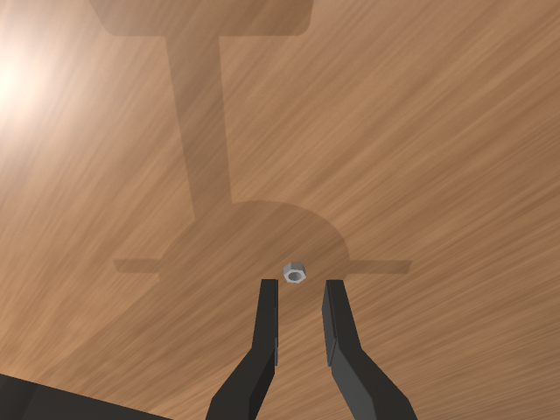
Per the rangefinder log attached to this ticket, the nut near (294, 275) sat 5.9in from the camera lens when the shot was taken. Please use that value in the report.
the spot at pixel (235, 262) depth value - 5.8in
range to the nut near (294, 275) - 5.9in
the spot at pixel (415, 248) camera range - 5.6in
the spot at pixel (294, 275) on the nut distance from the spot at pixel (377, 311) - 2in
